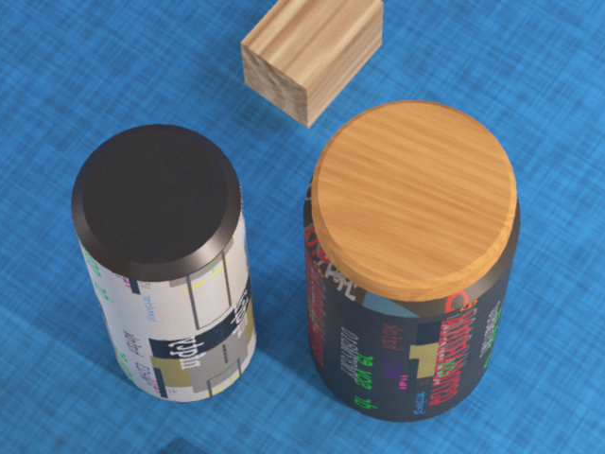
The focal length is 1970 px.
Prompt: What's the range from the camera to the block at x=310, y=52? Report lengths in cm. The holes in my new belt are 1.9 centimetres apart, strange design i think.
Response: ~73.9 centimetres

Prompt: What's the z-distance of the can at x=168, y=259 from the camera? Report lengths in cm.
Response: ~60.2 centimetres

